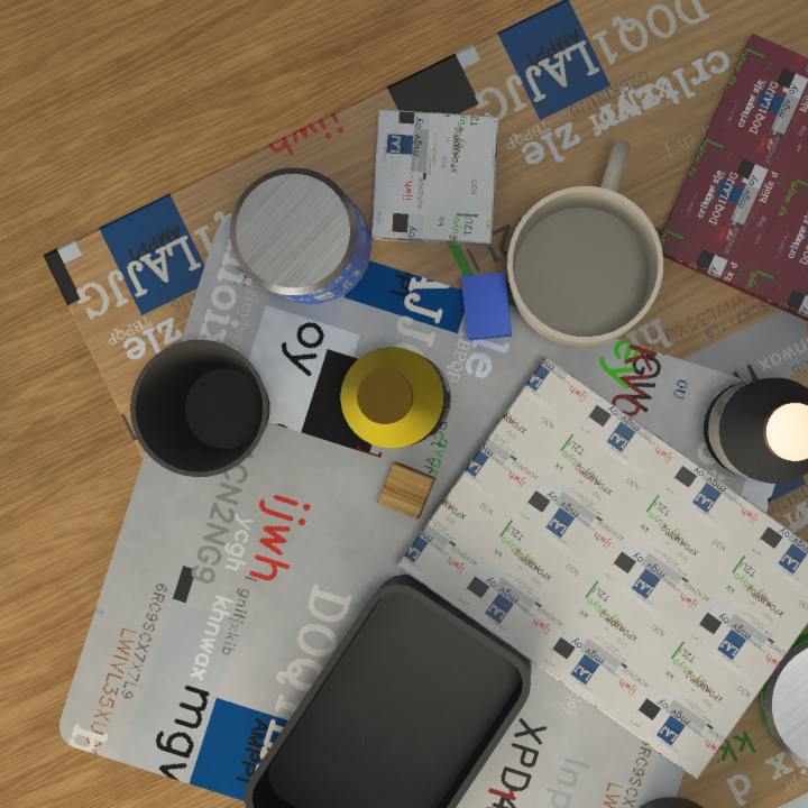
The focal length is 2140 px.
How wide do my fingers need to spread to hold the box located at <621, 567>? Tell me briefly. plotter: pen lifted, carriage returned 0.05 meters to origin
Close to 0.15 meters.
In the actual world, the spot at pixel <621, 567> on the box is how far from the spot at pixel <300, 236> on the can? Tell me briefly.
That's roughly 0.28 meters.
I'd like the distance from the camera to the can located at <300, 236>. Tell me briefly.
Depth: 1.23 meters.
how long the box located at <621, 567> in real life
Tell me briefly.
It's 0.22 meters long.
